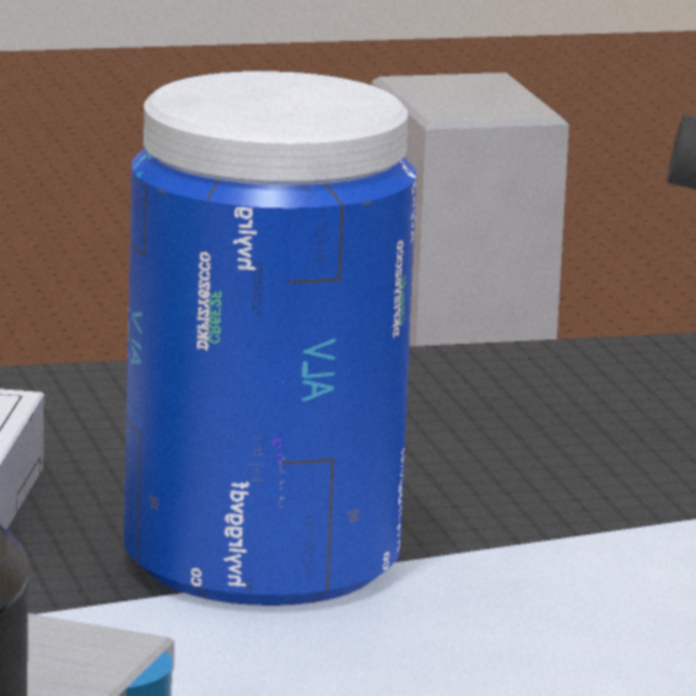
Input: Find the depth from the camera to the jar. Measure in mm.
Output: 1104
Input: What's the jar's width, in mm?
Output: 82
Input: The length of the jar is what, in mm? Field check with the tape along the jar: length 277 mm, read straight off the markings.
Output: 277
